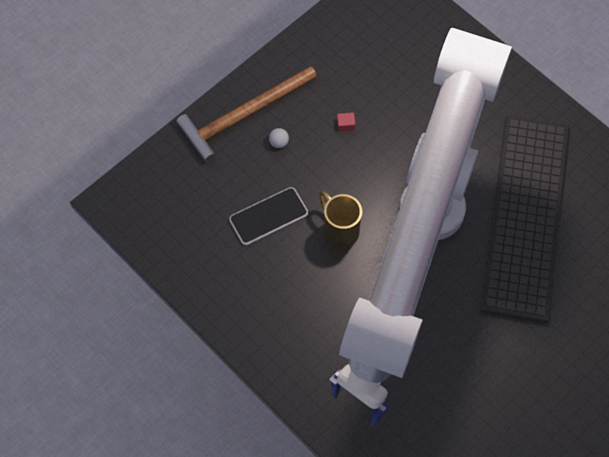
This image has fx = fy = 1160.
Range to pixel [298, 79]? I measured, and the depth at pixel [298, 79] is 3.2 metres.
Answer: 3.2 metres
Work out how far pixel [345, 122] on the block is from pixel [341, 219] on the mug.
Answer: approximately 0.28 metres
